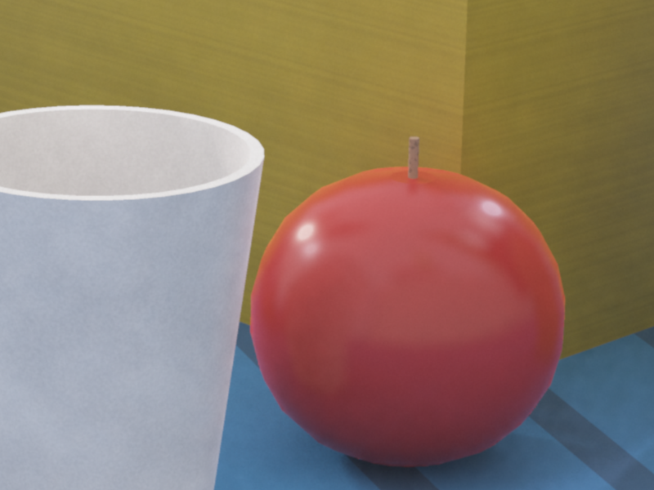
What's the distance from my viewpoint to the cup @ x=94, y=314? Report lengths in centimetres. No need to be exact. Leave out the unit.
66

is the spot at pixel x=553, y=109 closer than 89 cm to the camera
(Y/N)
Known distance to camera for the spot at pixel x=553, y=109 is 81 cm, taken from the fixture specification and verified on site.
Y

